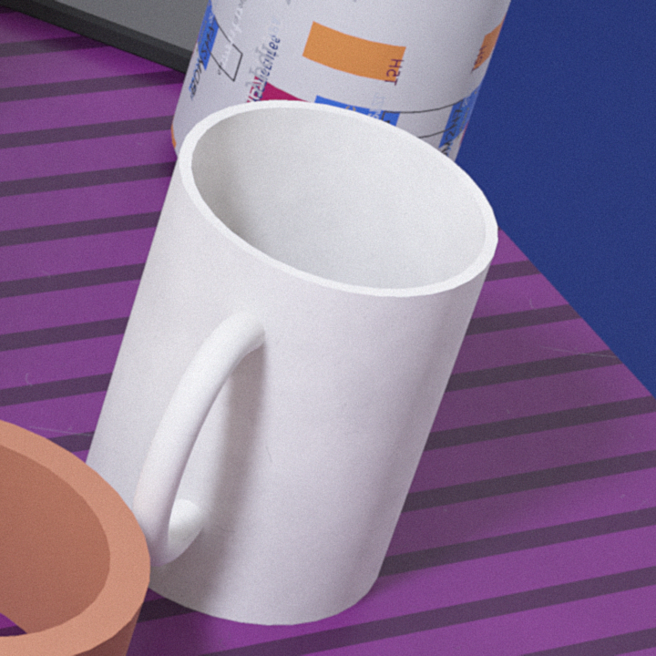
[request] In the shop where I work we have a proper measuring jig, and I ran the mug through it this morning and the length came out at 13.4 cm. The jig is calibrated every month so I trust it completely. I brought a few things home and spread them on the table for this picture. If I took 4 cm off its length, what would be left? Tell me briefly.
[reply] It works out to 9.4 cm.
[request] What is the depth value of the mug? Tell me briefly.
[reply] The camera is separated from the mug by 102.3 cm.
